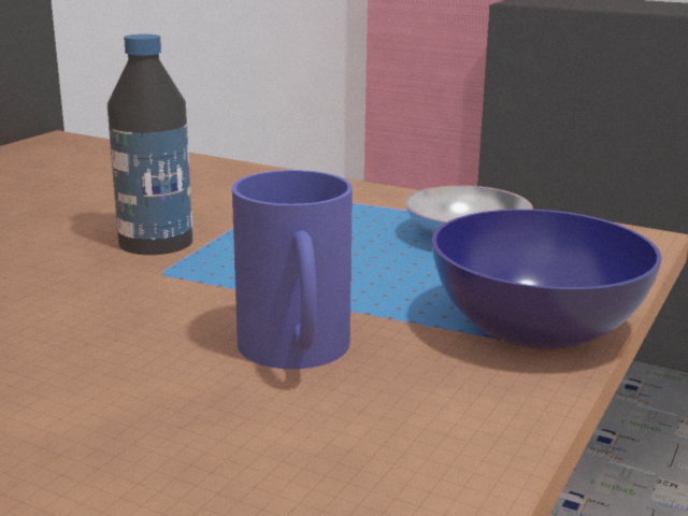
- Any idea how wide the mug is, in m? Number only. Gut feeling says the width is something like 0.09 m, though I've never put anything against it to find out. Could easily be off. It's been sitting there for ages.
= 0.076
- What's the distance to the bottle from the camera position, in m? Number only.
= 0.769
